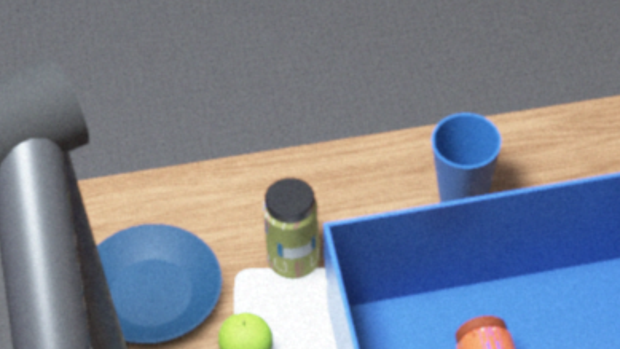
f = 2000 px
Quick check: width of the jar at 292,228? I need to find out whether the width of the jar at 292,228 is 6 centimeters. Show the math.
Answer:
Depth ≈ 229.1 cm
Opposite edges: (265, 229), (318, 226)
Size in the image = √((318 - 265)² + (229 - 226)²) = 53 px
True size = depth · size in the image / focal length = 229.1 · 53 / 2000 = 6.1 cm
